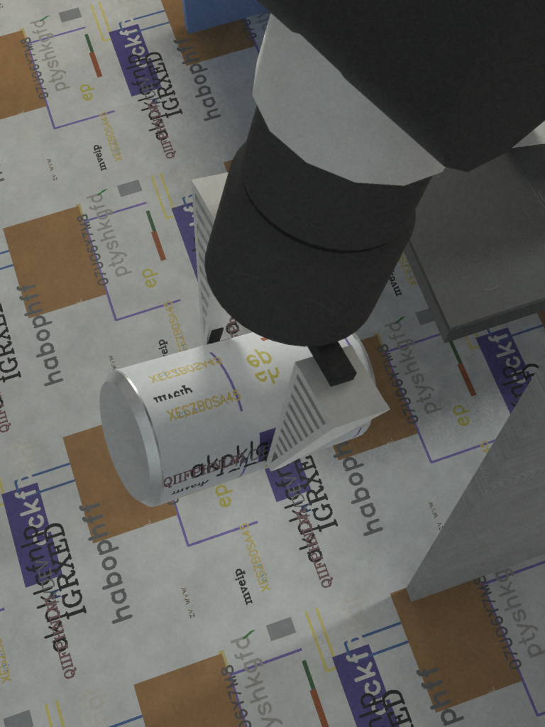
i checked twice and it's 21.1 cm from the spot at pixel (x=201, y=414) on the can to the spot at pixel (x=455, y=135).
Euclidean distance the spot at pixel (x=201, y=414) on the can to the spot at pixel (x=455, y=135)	21.1 cm.
